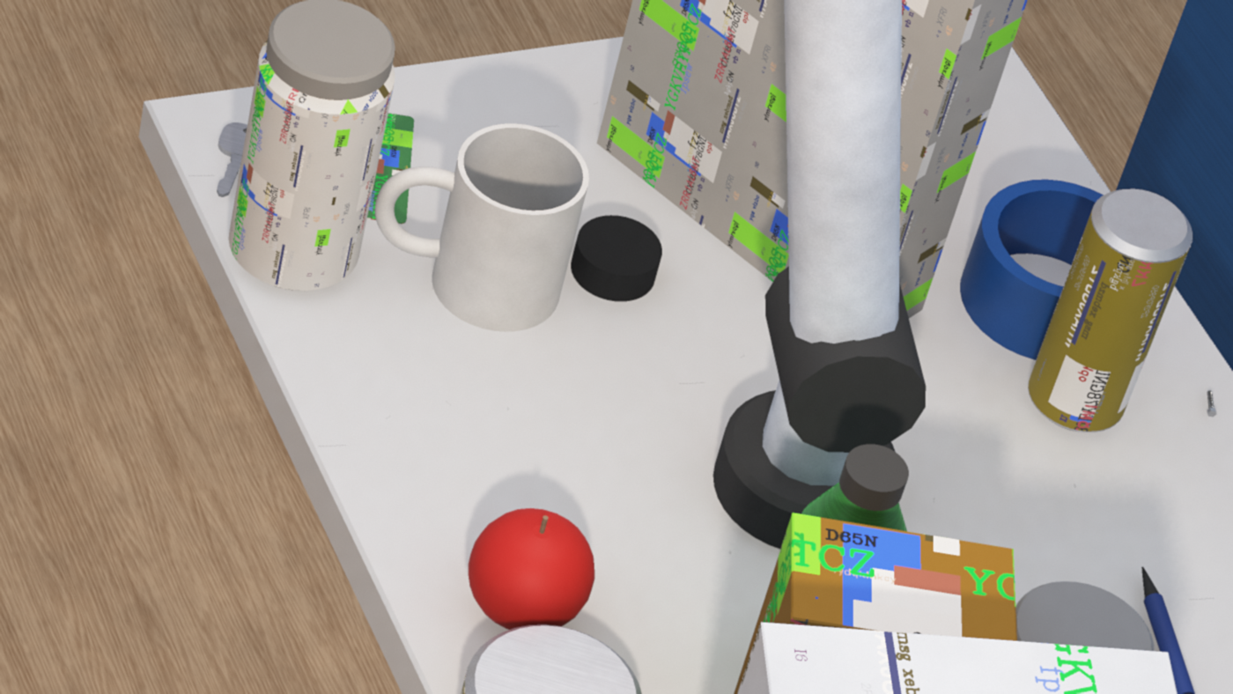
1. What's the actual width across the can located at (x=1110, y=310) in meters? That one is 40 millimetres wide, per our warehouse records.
0.04 meters
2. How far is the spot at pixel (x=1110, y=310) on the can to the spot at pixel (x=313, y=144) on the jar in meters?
Around 0.32 meters
